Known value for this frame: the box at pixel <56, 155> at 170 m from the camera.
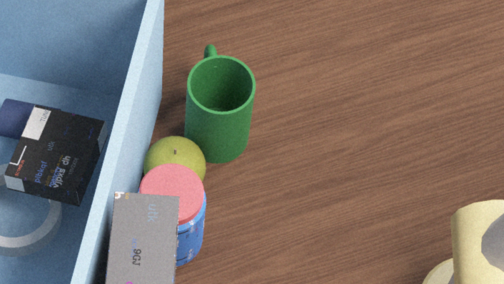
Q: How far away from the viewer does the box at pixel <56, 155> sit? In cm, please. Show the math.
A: 170 m can't be right, so I'll go by the picture.
Actual span ≈ 8.4 cm
Endpoints: (19, 139), (93, 169)
Span in pixels = sqrt((93 - 19)^2 + (169 - 139)^2) = 80 px
Focal length ≈ 1390 px
Depth = focal length * actual span / span in pixels = 1390 * 8.4 / 80 = 145.9 cm
